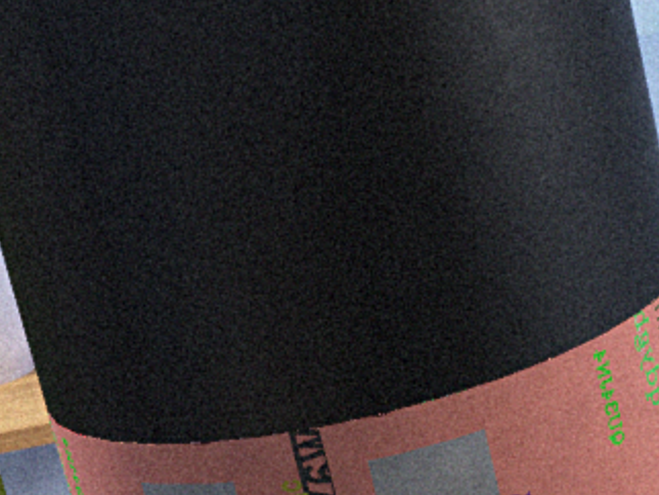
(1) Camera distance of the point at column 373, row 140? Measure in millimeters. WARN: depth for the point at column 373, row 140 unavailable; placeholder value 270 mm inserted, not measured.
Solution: 254 mm
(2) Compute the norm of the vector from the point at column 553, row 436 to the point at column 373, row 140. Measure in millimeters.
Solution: 43 mm
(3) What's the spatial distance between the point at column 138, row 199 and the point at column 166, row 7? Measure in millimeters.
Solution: 23 mm
